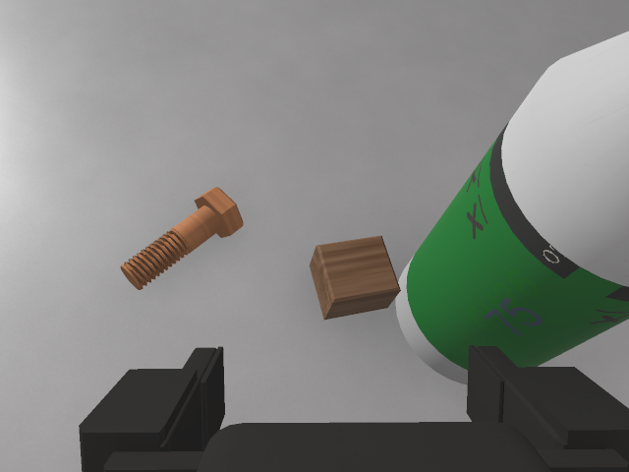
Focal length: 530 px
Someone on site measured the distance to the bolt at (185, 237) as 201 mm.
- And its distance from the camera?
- 201 mm
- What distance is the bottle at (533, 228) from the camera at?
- Approximately 129 mm
